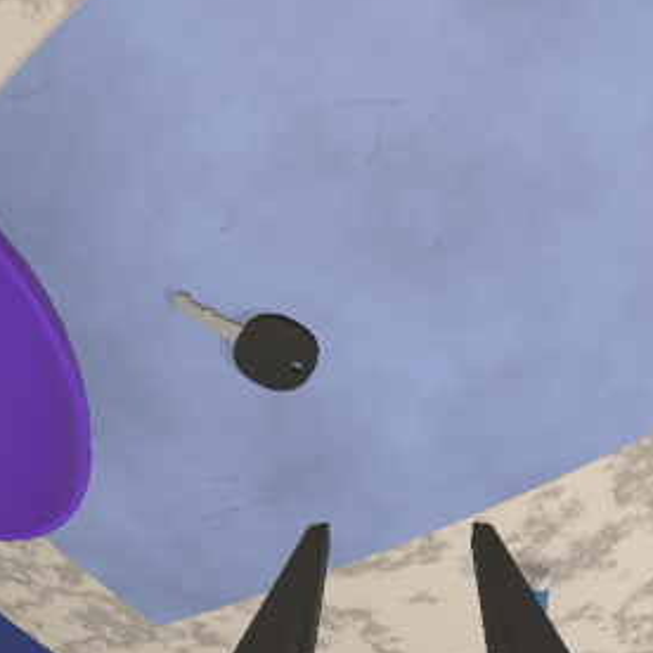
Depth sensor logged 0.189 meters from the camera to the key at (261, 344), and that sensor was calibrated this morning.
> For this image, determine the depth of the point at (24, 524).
0.204 meters
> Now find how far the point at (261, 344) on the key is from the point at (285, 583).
0.111 meters
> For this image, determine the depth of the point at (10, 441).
0.218 meters
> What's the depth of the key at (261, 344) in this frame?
0.189 meters
